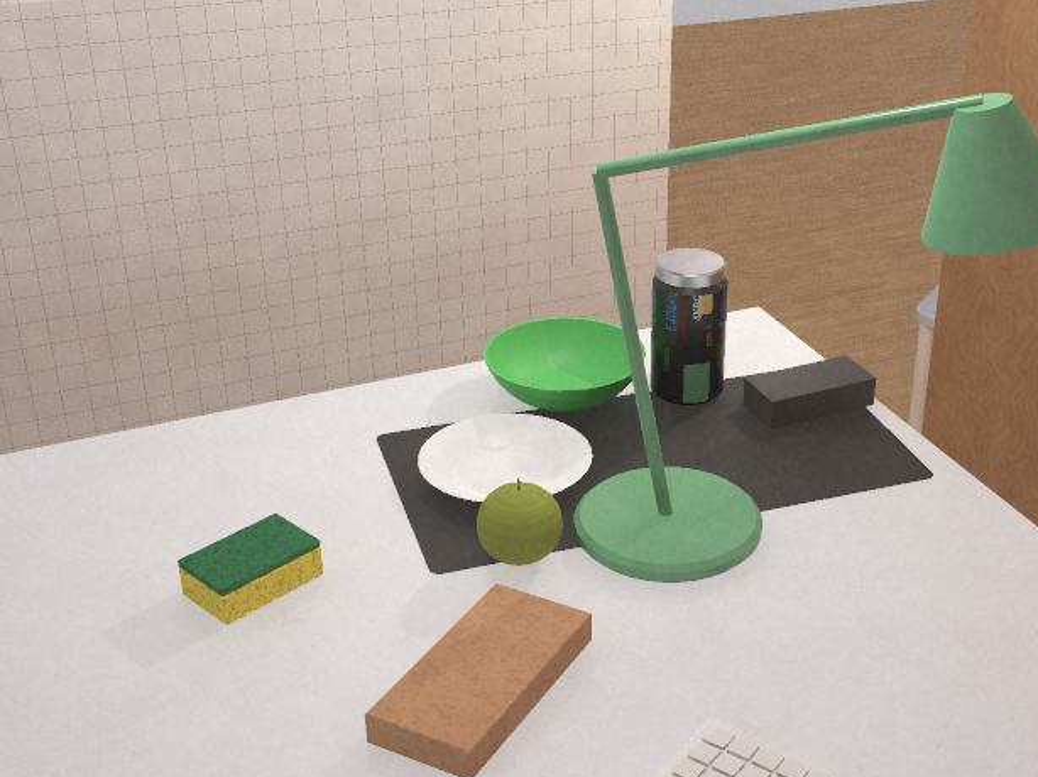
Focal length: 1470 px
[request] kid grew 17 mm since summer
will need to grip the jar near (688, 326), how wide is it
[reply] 71 mm
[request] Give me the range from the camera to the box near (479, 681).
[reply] 1014 mm
